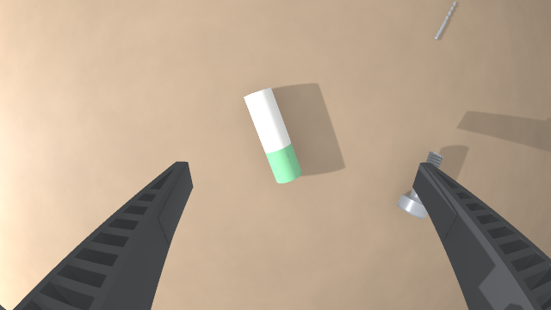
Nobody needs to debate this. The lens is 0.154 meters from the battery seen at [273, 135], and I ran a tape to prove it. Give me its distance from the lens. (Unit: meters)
Based on your figure, 0.154 meters.
